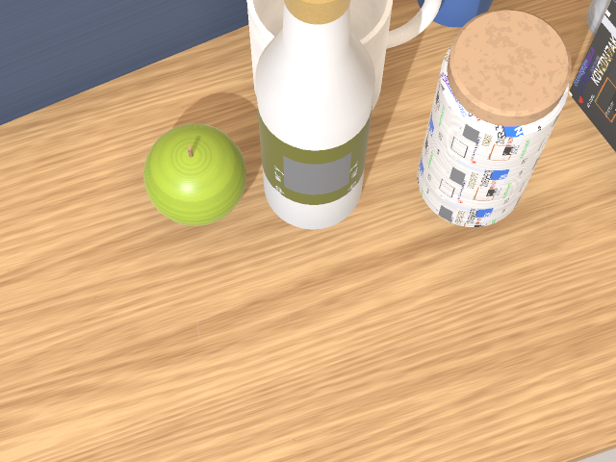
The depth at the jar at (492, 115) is 566 millimeters.
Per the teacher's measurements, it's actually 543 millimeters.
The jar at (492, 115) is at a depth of 543 millimeters.
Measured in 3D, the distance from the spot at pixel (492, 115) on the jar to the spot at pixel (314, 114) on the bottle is 83 millimeters.
